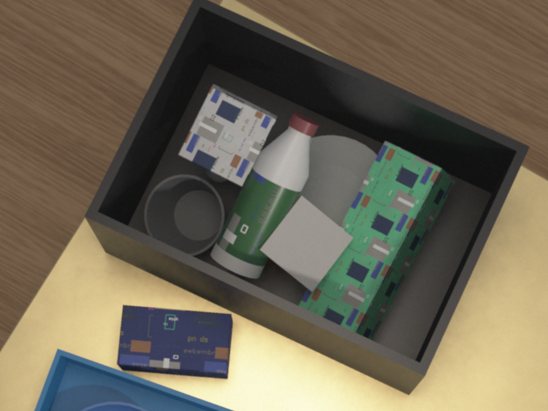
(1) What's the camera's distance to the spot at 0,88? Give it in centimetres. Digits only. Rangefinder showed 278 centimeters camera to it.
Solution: 278
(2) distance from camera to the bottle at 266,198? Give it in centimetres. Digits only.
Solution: 184
